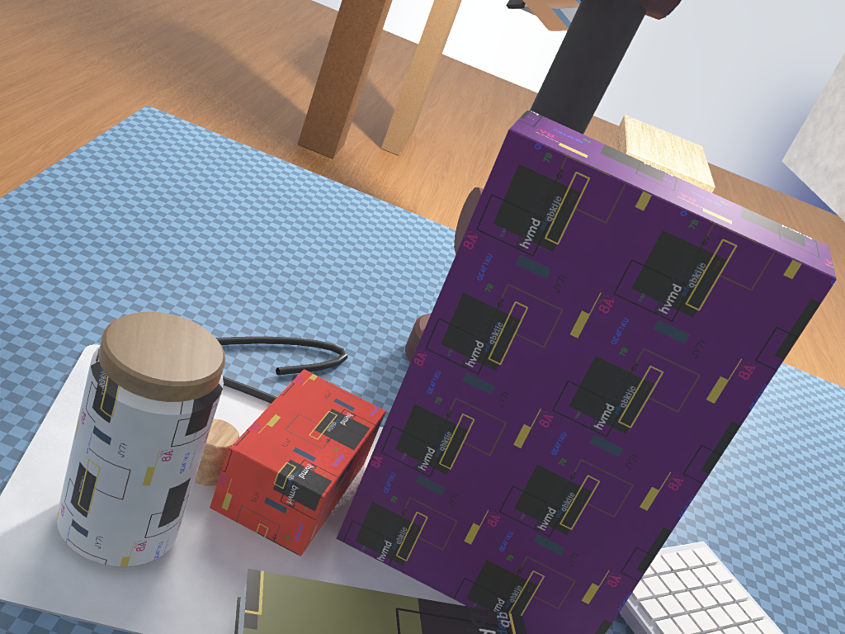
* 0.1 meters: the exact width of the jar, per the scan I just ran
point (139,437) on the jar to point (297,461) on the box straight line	0.188 meters
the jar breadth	0.1 meters
